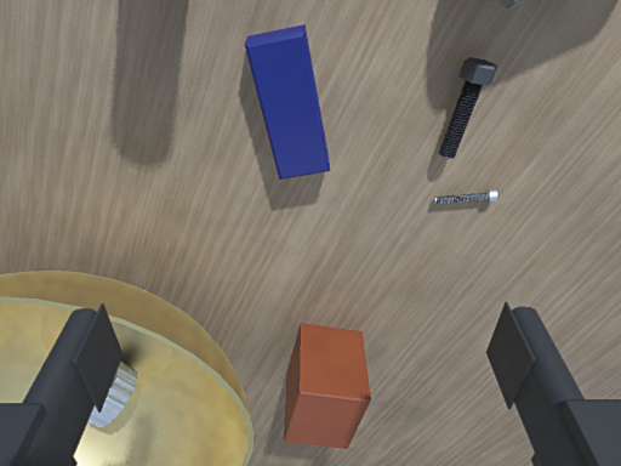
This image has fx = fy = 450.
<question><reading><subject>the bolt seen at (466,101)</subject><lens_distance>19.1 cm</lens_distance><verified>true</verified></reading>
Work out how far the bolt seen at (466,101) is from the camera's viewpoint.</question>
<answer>19.1 cm</answer>
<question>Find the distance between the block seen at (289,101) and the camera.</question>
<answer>about 18.4 cm</answer>
